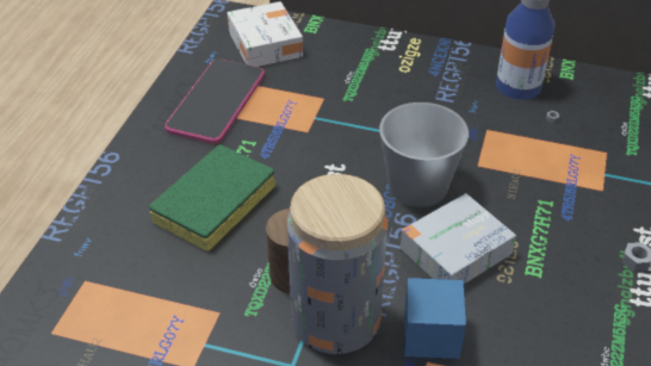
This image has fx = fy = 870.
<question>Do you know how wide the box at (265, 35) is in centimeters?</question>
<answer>~7.9 cm</answer>
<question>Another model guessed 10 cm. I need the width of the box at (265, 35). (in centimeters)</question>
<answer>~7.9 cm</answer>
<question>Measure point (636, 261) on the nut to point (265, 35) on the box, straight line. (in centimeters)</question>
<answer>~51.5 cm</answer>
